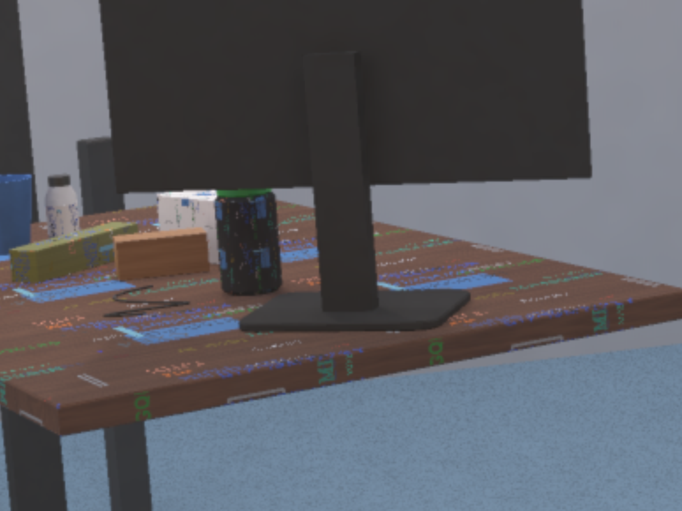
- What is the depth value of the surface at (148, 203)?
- 5.74 m
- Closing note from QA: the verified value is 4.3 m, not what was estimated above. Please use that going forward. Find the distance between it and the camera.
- 4.3 m
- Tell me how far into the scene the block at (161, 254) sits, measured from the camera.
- 2.1 m
